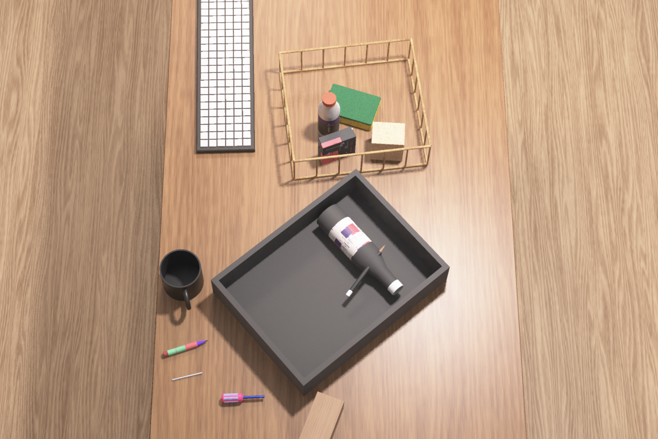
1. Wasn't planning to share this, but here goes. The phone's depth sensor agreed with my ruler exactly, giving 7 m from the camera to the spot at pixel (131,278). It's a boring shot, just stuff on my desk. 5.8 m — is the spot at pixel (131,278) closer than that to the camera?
no
